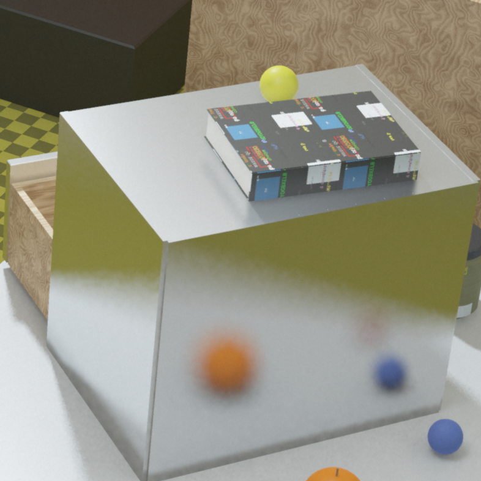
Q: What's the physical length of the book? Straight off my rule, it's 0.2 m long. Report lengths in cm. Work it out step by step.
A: Actual size = 20.0 cm (from the question)
No estimate is needed, so the answer is 20.0 cm.
